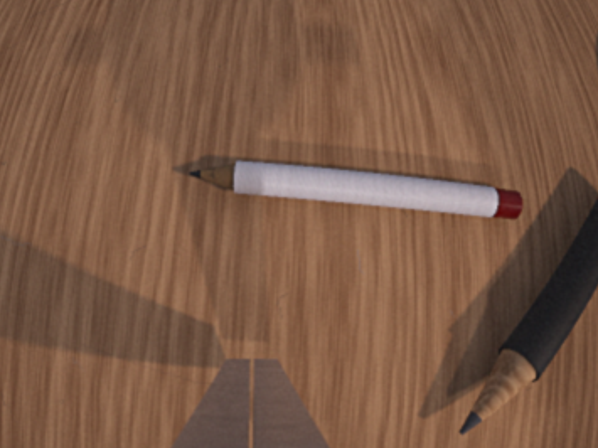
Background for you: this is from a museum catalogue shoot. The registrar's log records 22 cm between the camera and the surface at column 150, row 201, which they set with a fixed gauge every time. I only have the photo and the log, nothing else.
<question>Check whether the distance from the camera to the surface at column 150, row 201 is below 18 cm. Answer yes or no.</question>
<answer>No</answer>
